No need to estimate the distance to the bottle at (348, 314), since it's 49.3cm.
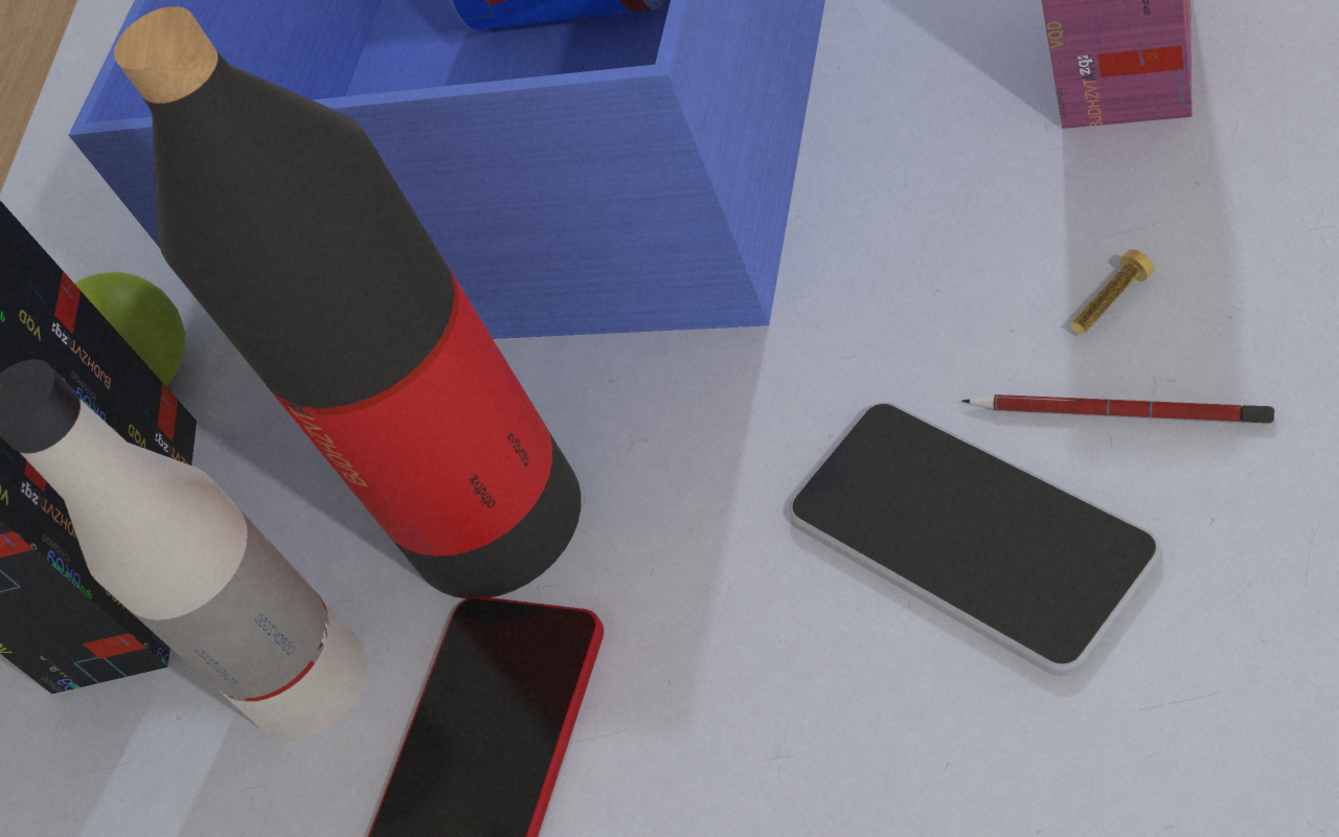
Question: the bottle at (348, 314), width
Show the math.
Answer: Depth = 49.3 cm (as stated)
Edges: (252, 367), (424, 228)
Size in the image = √((424 − 252)² + (367 − 228)²) = 221 px
Focal length ≈ 1710 px
Actual size = depth × size in the image / focal length = 49.3 × 221 / 1710 = 6.4 cm
